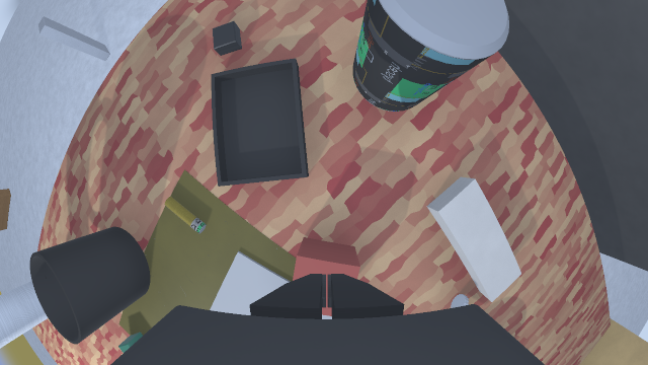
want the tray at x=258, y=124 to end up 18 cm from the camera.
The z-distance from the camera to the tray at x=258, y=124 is 20 cm.
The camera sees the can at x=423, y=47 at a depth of 8 cm.
